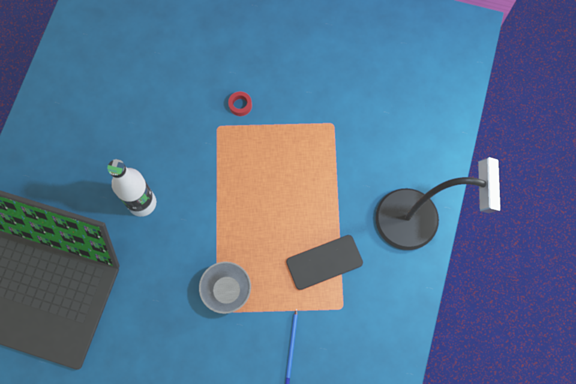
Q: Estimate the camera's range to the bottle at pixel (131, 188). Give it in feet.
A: The bottle at pixel (131, 188) sits 4.3 feet from the camera.
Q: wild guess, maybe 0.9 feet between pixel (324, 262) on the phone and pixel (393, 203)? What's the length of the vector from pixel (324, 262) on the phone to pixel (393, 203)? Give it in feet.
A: In the real scene, pixel (324, 262) on the phone and pixel (393, 203) are separated by 0.6 feet, point to point.
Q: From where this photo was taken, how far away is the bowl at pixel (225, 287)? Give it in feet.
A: The depth at the bowl at pixel (225, 287) is 4.6 feet.
